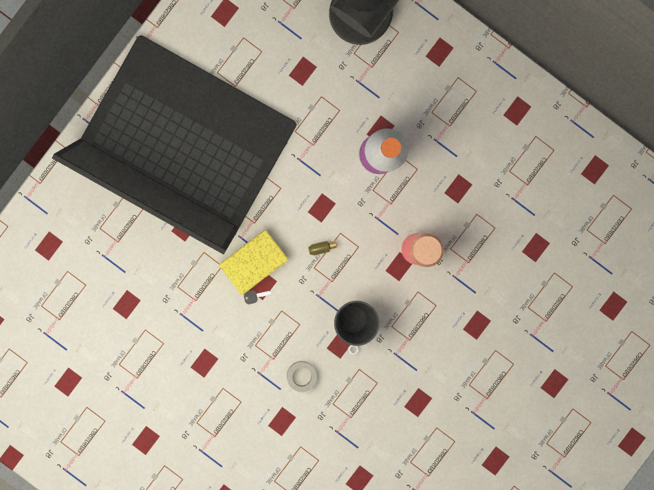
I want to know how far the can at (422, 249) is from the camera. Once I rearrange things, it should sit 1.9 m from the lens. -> 2.19 m.
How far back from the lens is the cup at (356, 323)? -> 2.32 m.
